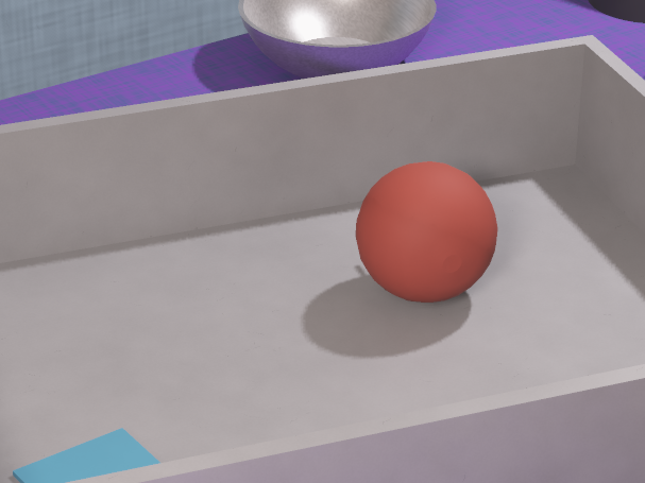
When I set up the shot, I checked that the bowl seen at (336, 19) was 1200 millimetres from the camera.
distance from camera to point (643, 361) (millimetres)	902
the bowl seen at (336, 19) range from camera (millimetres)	1200
